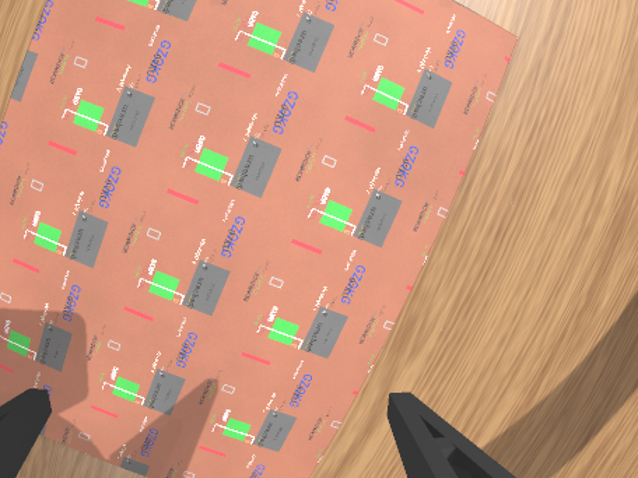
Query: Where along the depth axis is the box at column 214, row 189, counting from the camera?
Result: Roughly 193 millimeters.
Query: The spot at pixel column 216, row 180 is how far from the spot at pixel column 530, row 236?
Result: Roughly 168 millimeters.
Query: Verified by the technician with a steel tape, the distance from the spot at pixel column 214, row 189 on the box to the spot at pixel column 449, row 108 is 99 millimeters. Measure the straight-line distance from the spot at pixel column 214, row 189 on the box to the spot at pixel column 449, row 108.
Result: 99 millimeters.
